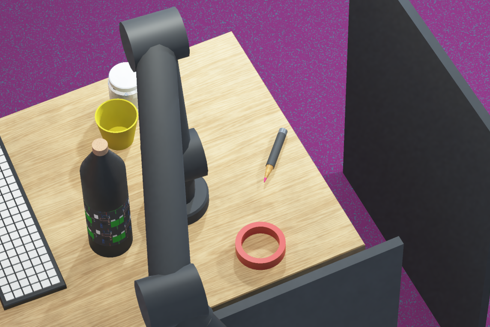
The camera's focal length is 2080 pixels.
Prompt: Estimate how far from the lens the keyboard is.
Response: 4.18 meters

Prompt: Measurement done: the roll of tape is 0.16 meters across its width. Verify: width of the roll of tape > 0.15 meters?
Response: Yes

